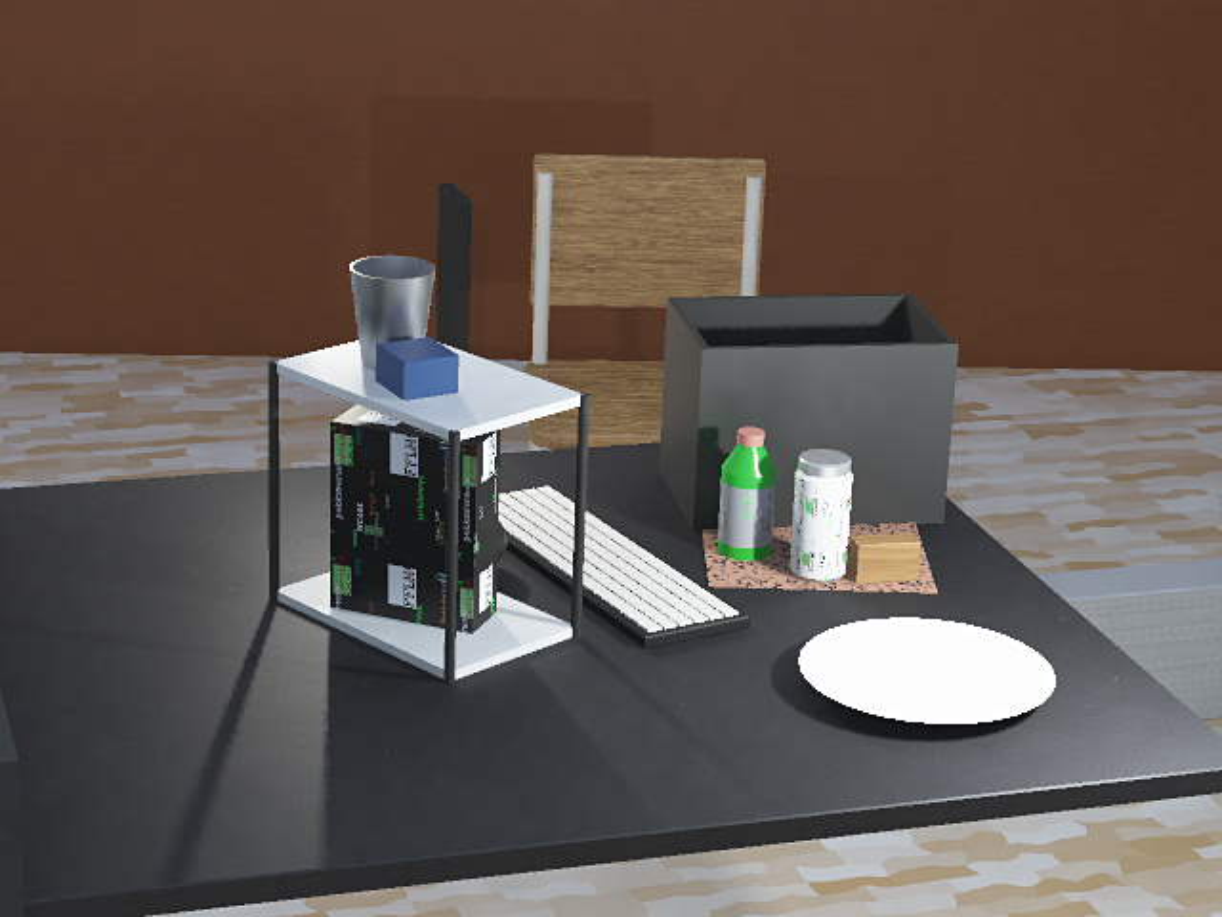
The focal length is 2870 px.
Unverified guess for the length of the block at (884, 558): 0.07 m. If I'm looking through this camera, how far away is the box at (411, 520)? Maybe 2.96 m.
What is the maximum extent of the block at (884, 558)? Around 0.08 m, longest side.
